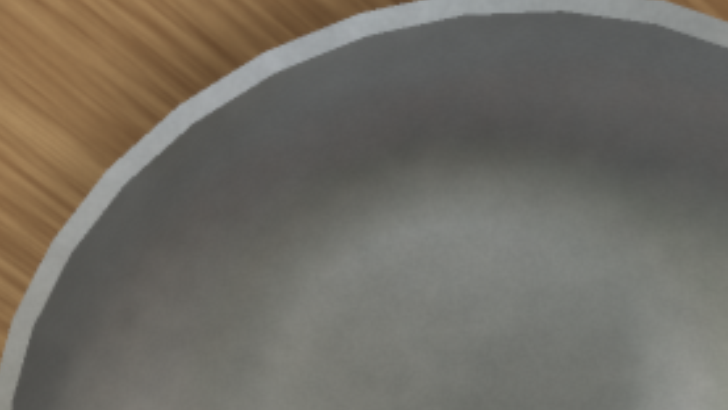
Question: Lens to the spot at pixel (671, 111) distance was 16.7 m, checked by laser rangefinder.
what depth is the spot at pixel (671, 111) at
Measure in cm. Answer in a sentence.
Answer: It looks closer to 16.7 cm, so I'd double-check that 16.7 m.

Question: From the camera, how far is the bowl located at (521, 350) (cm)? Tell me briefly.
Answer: Depth: 19.3 cm.

